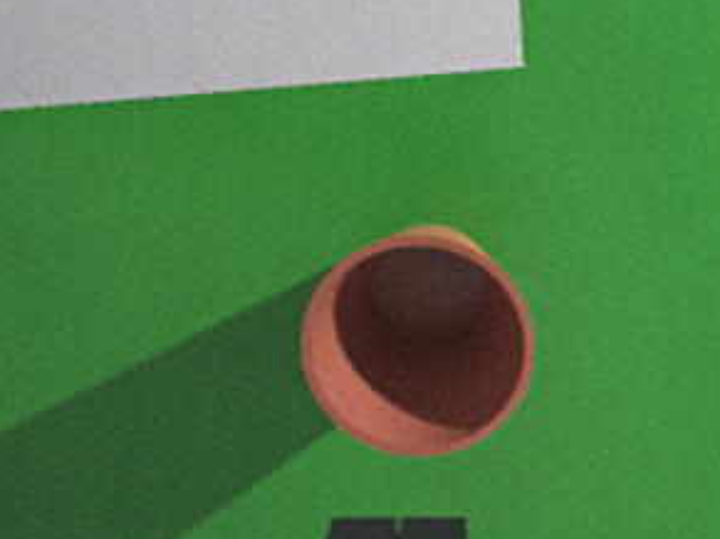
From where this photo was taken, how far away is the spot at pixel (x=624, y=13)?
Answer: 10.8 in
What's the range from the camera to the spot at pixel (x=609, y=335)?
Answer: 11.9 in
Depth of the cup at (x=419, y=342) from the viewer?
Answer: 12.1 in
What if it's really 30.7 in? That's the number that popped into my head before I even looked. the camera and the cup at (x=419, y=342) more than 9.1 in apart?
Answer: Yes
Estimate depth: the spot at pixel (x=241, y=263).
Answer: 12.5 in
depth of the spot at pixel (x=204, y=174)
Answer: 12.2 in
